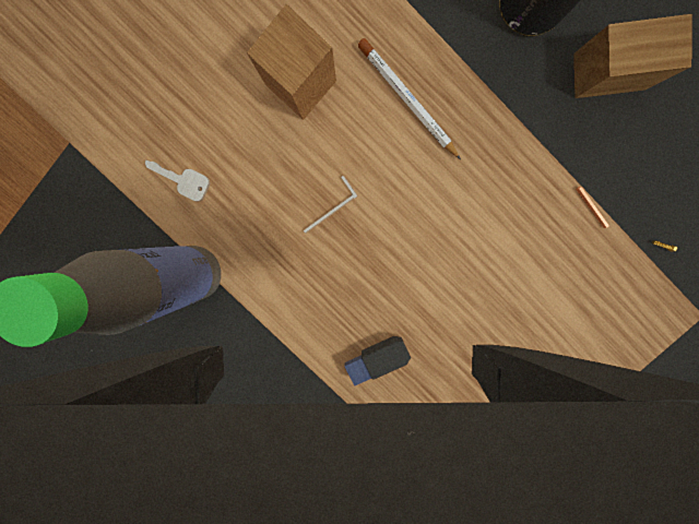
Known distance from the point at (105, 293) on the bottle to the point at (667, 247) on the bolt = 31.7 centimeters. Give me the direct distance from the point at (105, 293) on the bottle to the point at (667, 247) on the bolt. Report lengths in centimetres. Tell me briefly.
From what you told me, 31.7 centimeters.

